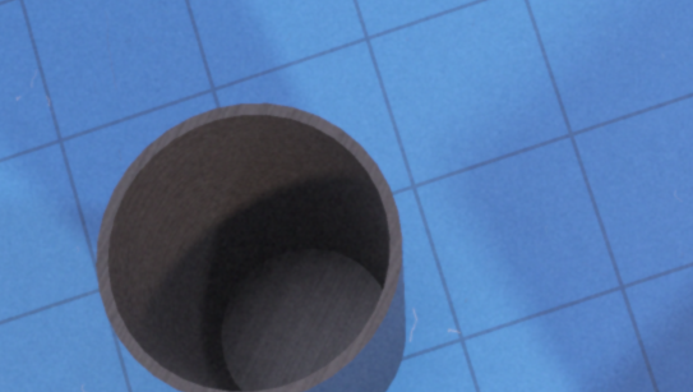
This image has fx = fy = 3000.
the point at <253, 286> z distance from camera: 820 mm.
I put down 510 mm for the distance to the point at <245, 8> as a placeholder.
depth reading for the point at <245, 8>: 847 mm.
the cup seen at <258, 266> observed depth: 821 mm.
